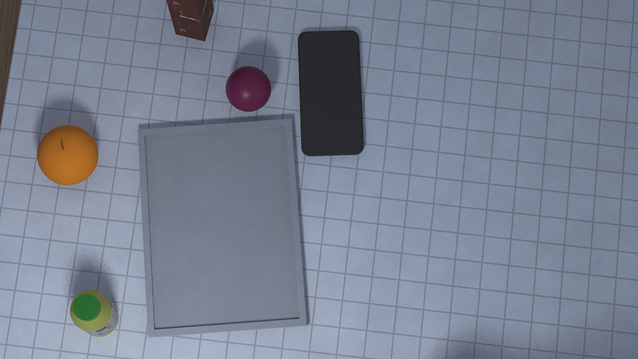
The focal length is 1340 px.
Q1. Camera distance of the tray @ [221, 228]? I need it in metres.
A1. 1.65

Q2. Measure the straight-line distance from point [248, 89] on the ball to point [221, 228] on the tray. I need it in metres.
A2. 0.17

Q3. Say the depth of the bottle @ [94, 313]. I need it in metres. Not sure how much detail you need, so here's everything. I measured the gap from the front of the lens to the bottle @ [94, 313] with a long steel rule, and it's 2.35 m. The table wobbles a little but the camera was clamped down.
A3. 2.35

